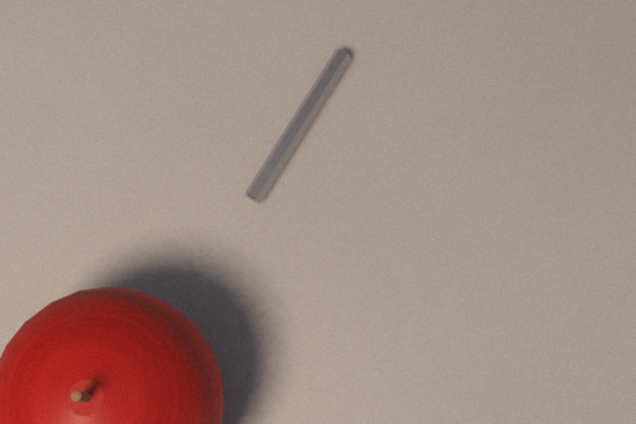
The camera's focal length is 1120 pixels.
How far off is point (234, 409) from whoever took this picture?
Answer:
Approximately 330 millimetres
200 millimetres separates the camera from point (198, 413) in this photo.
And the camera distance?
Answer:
200 millimetres
